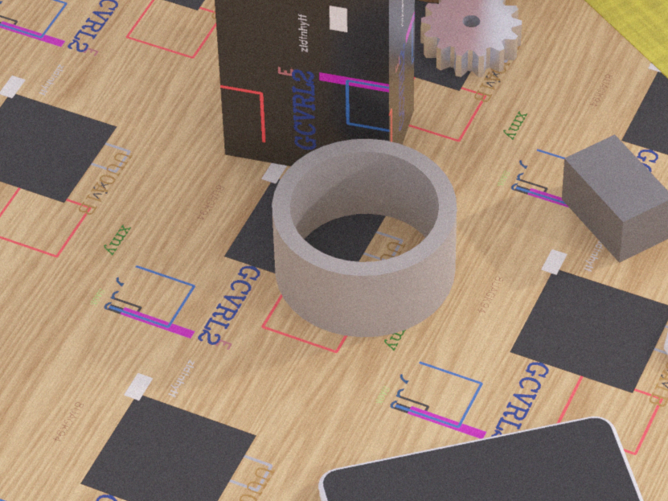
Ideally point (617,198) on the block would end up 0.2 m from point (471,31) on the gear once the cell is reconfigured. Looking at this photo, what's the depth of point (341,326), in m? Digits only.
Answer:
1.4
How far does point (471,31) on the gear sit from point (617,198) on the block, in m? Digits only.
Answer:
0.16
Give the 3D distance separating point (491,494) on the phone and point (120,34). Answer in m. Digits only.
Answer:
0.38
